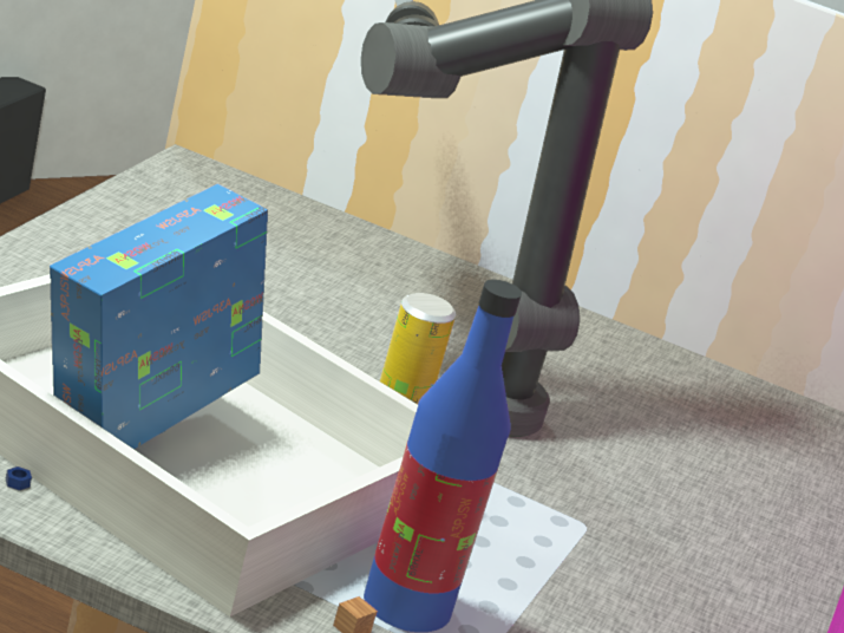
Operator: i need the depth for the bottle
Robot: about 1.48 m
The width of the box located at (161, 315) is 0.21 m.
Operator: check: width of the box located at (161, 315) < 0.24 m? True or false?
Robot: true
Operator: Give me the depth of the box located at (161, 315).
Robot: about 1.59 m
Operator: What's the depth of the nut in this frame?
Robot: about 1.58 m
